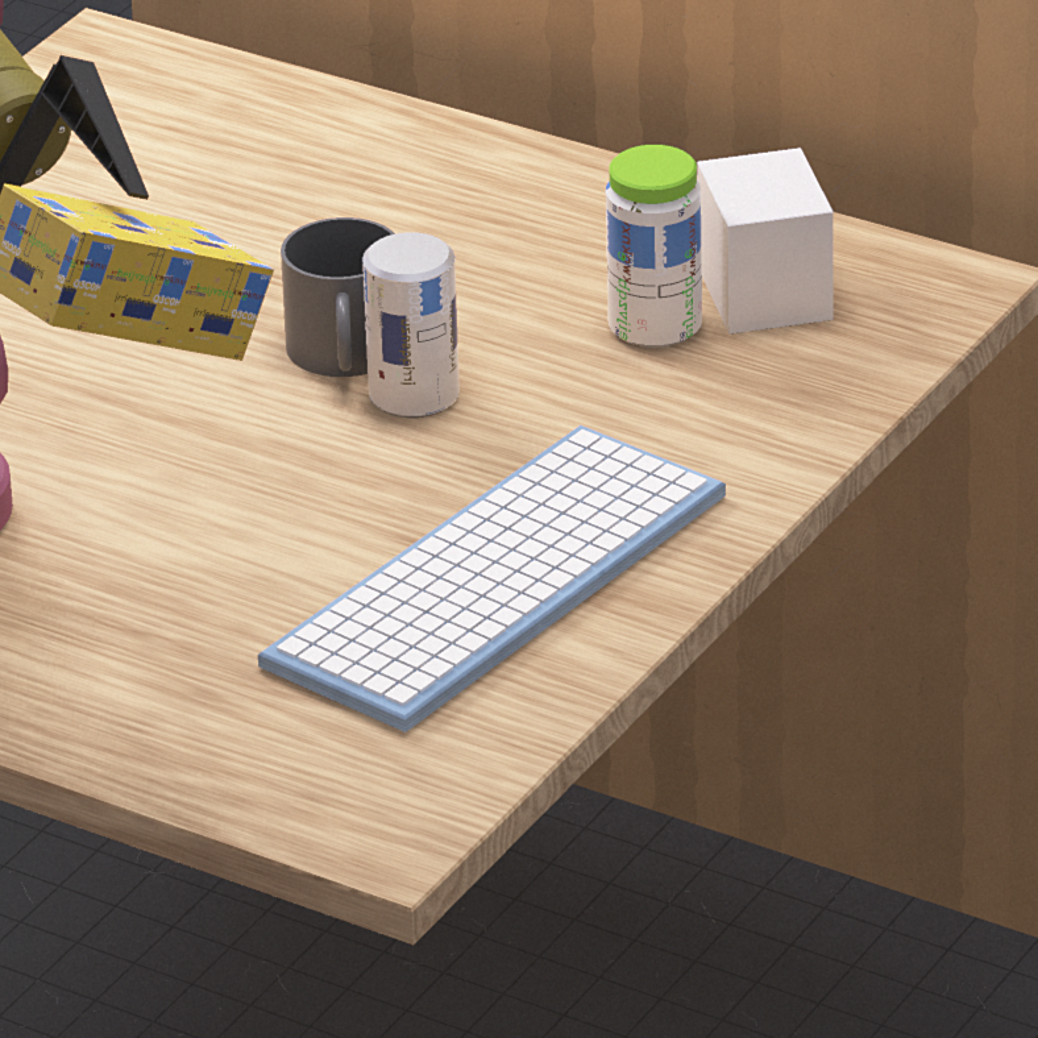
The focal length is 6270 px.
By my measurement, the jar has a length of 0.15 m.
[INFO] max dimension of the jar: 0.15 m
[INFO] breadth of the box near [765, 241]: 0.1 m
